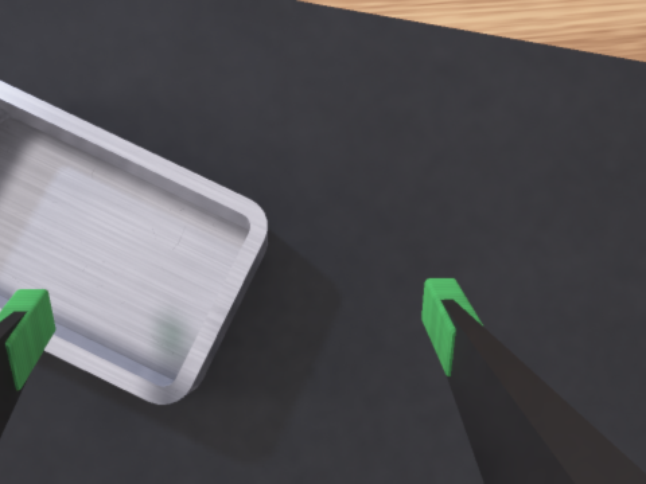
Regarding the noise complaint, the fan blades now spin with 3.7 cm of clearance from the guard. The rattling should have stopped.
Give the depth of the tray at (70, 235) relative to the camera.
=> approx. 26.2 cm
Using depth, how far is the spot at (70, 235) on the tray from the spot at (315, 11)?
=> approx. 15.4 cm
